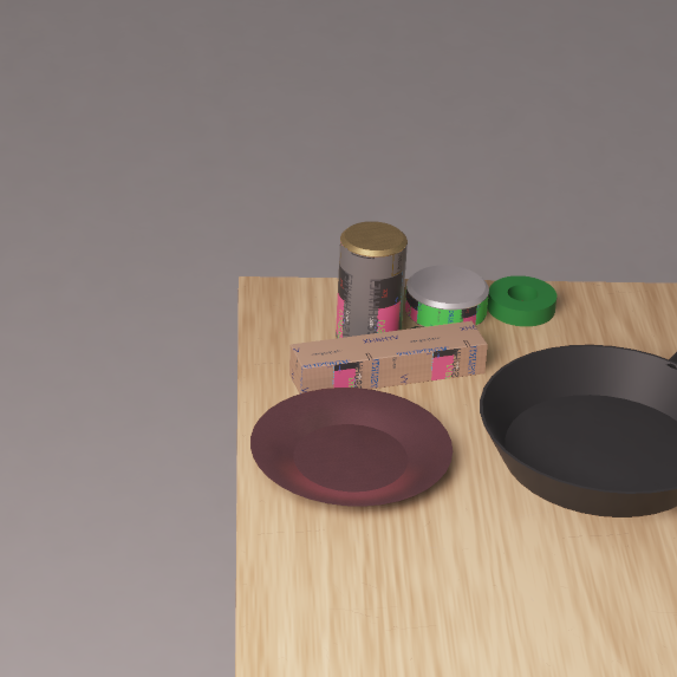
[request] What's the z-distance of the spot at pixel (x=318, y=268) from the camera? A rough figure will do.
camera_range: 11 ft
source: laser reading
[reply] That's 11 ft.
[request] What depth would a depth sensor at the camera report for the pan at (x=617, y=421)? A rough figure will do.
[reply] It's 5 ft away.
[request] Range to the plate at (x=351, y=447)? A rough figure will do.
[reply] Depth: 5 ft.
